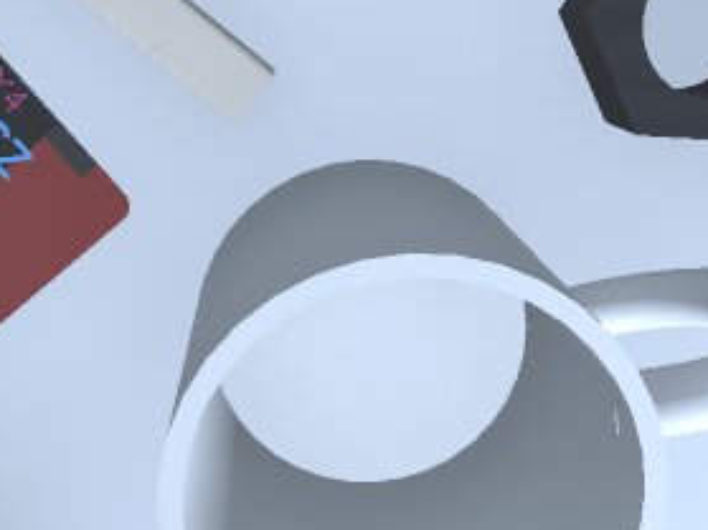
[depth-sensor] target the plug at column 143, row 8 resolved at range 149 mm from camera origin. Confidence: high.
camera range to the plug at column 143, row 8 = 149 mm
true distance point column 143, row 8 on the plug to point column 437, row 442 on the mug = 71 mm
